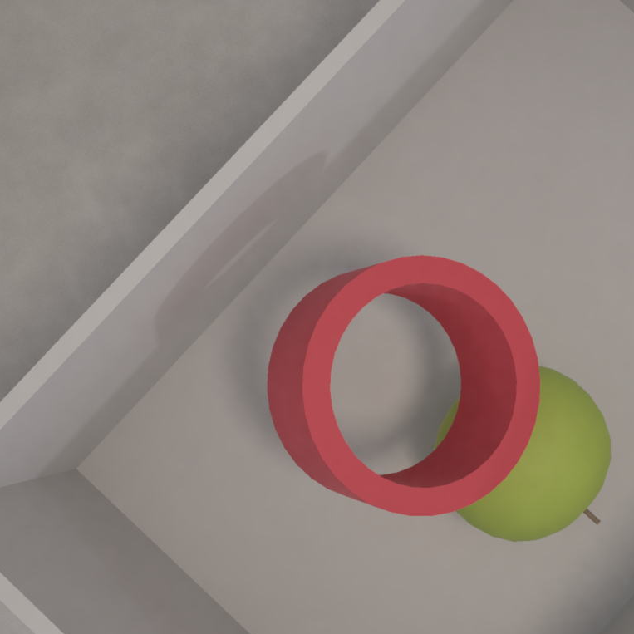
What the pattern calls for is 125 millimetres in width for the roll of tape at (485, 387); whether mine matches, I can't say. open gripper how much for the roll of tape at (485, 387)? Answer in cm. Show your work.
Distance from the camera ≈ 37.9 cm
Edge pixels: (275, 427), (535, 353)
Size in the image = √((535 − 275)² + (427 − 353)²) = 270 px
Focal length ≈ 970 px
Actual size = distance from the camera × size in the image / focal length = 37.9 × 270 / 970 = 10.5 cm
